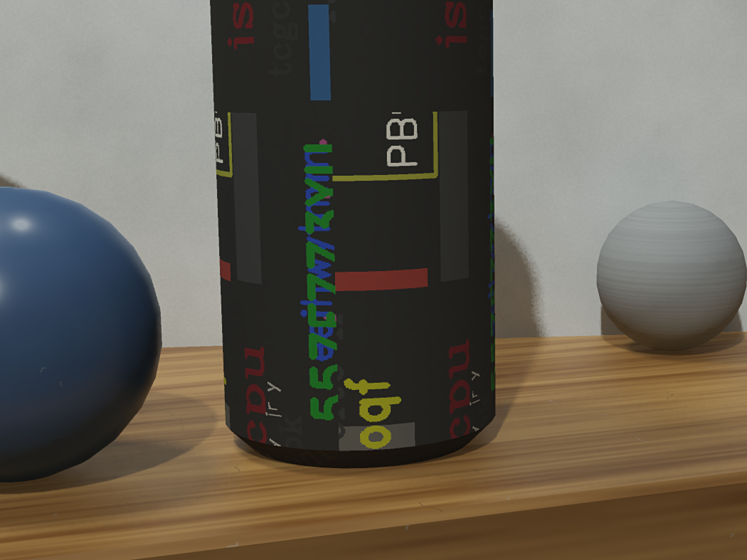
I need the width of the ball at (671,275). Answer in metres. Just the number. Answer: 0.048
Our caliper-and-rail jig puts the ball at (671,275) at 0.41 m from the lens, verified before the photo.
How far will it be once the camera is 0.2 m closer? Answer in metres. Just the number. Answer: 0.21
